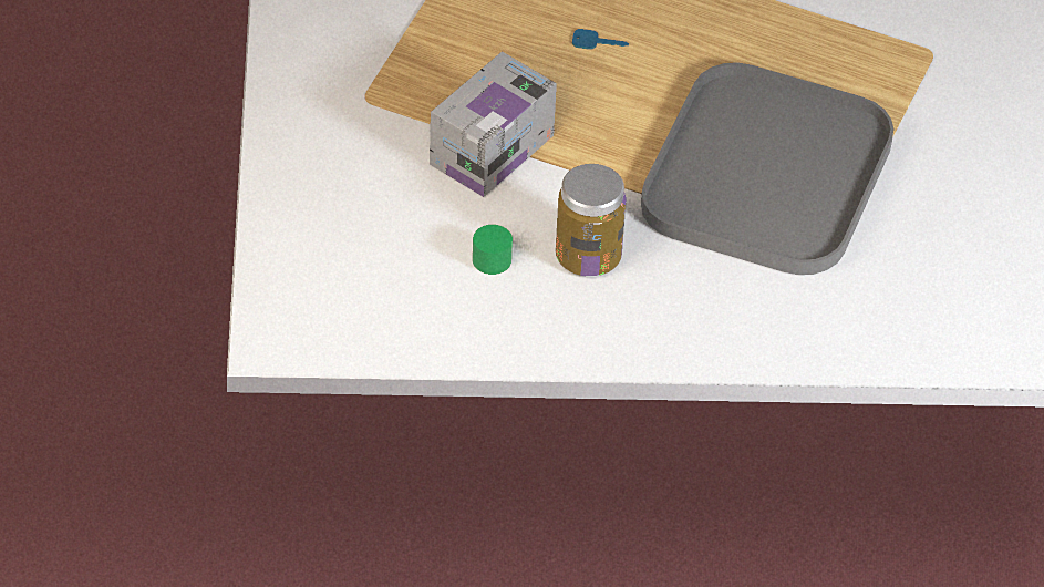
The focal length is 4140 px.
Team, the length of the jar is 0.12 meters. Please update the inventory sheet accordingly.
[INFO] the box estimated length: 0.15 meters.
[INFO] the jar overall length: 0.12 meters.
